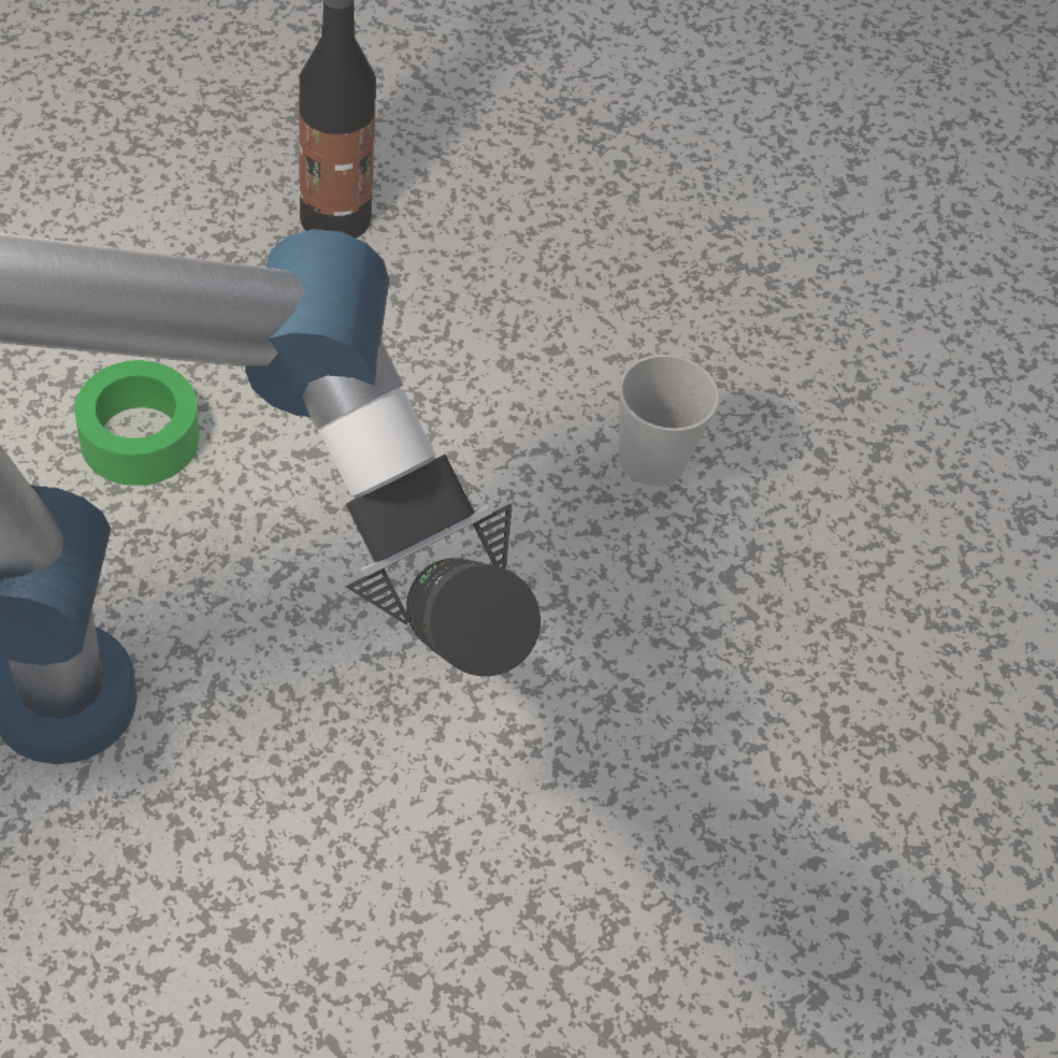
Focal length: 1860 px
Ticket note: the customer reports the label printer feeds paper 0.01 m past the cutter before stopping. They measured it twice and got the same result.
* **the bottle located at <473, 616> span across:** 0.07 m
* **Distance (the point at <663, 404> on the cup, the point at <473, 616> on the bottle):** 0.57 m
